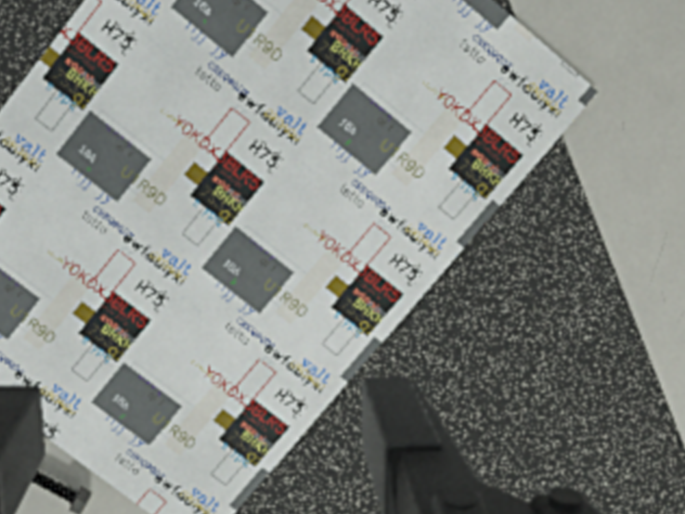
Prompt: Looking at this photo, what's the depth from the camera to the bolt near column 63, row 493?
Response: approximately 41.4 cm

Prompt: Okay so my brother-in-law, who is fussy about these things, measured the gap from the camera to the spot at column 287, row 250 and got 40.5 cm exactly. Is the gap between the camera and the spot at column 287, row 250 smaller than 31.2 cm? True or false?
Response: false

